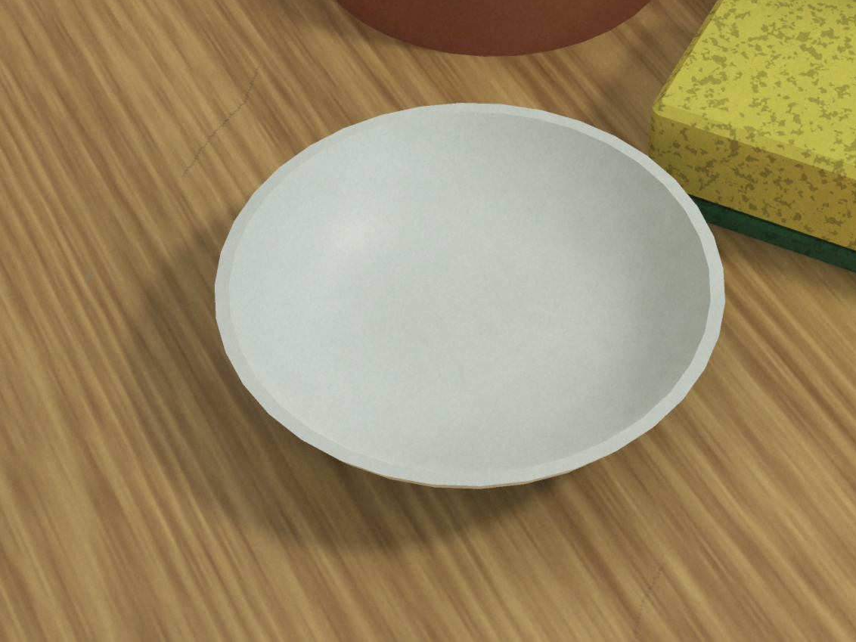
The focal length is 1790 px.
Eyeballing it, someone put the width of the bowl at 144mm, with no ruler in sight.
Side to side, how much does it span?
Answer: 106mm
